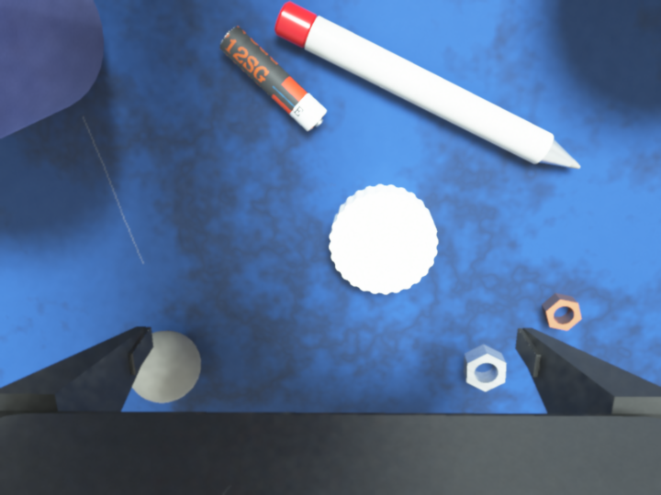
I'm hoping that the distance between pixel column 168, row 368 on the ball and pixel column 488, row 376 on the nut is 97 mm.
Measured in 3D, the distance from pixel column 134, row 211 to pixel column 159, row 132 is 36 mm.
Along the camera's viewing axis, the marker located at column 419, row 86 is 189 mm out.
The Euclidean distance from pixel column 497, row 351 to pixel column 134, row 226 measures 165 mm.
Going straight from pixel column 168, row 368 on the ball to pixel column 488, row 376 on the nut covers 136 mm.
